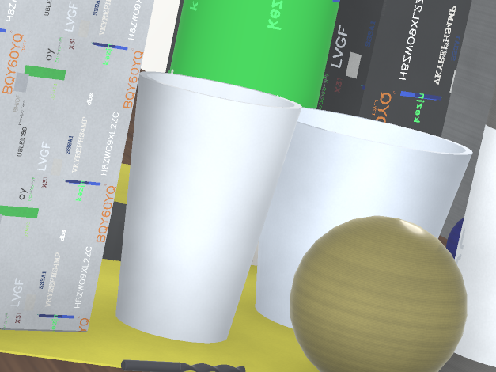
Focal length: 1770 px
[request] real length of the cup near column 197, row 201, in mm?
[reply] 110 millimeters
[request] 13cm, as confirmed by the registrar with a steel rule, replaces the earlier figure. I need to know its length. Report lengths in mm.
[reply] 130 millimeters
